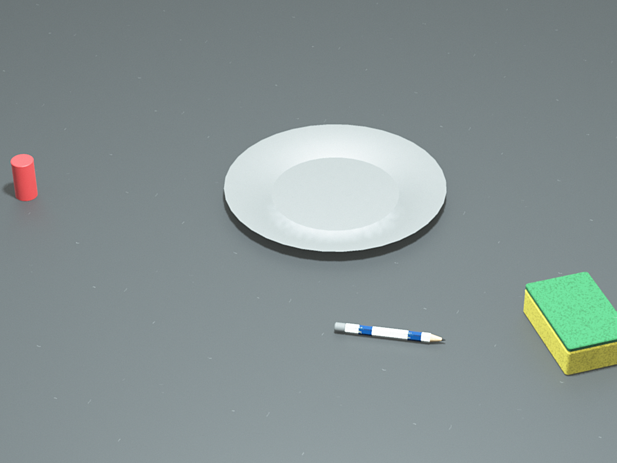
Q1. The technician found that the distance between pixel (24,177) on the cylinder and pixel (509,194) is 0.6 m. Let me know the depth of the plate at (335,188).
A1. ~2.1 m

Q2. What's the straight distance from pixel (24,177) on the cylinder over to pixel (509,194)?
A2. 0.6 m

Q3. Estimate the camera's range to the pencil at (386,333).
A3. ~1.8 m

